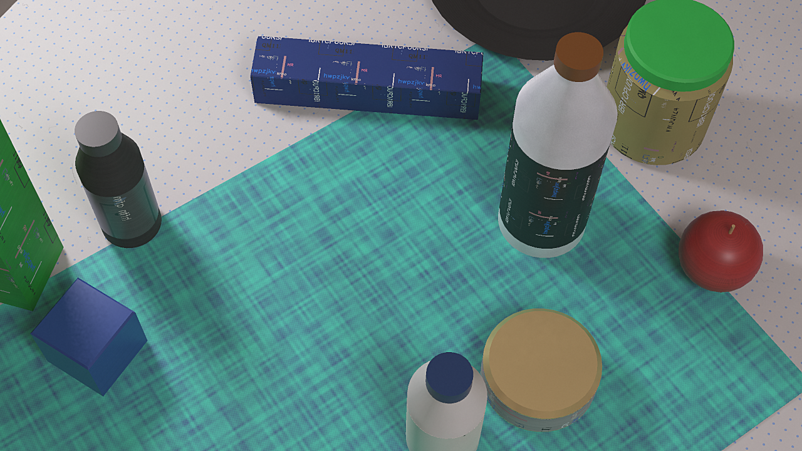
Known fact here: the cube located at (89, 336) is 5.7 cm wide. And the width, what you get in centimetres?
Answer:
5.7 cm
